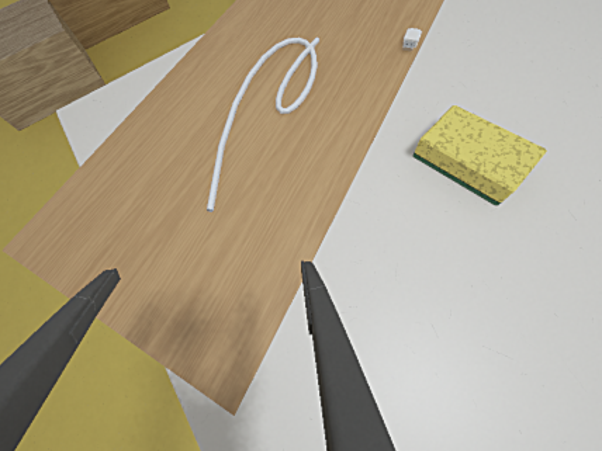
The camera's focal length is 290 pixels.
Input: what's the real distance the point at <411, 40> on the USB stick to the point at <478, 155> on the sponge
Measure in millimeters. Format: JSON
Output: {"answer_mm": 196}
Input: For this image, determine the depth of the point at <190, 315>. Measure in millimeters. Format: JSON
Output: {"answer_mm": 252}
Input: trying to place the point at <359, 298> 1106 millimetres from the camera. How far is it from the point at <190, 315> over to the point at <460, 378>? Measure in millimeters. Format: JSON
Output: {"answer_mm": 215}
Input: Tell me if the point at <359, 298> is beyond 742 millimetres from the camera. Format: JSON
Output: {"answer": false}
